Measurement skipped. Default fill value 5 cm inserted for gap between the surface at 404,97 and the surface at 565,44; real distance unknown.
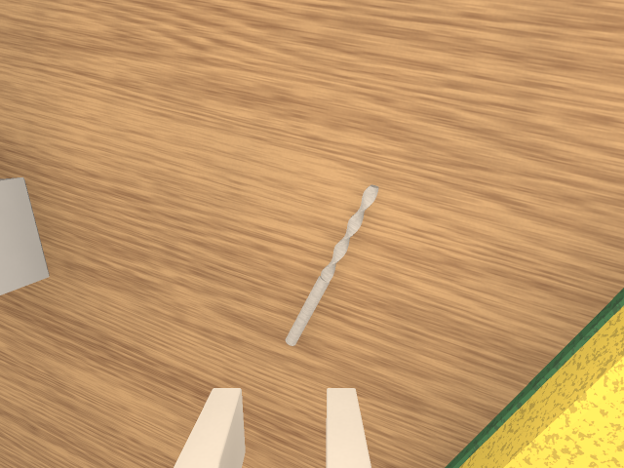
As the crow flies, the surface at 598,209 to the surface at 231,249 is 10 cm.
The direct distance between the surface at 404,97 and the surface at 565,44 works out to 4 cm.
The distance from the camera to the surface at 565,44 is 10 cm.
